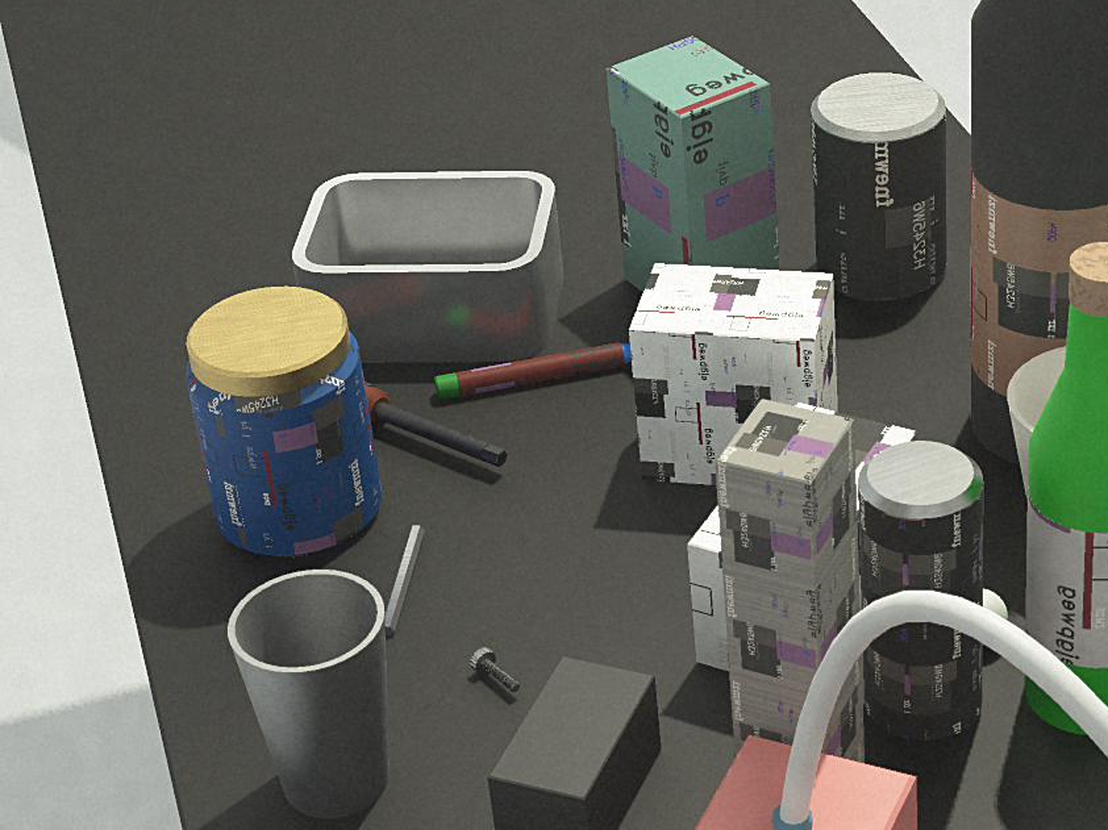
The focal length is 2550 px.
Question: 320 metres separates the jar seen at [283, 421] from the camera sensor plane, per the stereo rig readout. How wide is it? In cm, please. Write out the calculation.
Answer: 320 metres can't be right, so I'll go by the picture.
Depth ≈ 124.8 cm
Endpoints: (199, 438), (367, 405)
Apparent span = √((367 - 199)² + (438 - 405)²) = 171 px
Real span = depth · apparent span / focal length = 124.8 · 171 / 2550 = 8.4 cm
